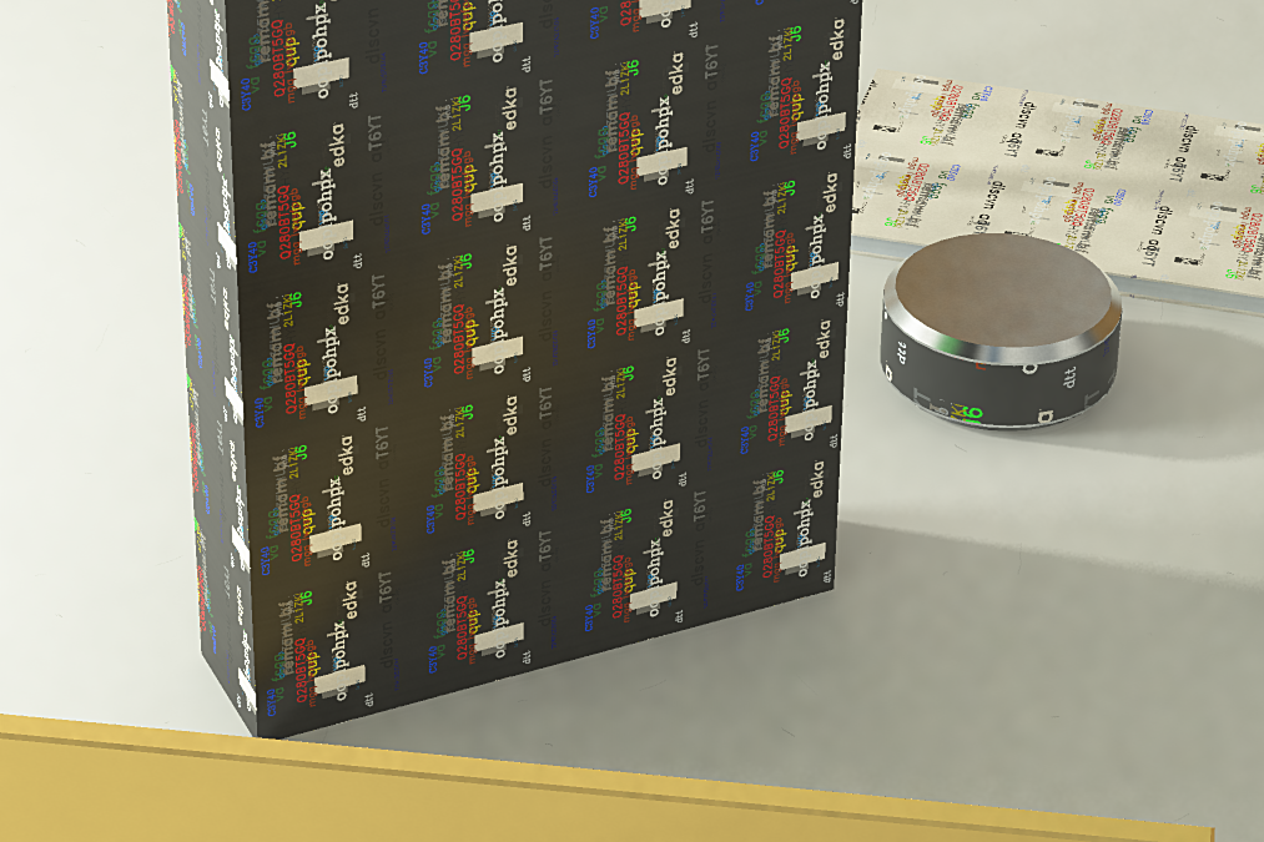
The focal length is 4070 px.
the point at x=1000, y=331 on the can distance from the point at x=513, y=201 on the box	0.27 metres.
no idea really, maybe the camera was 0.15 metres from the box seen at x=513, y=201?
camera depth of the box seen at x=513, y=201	1.21 metres.
